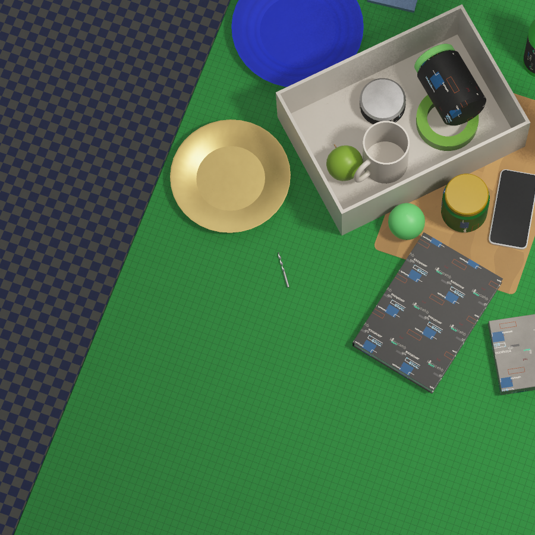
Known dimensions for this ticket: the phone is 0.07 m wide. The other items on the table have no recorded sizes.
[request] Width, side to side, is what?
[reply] 0.07 m.
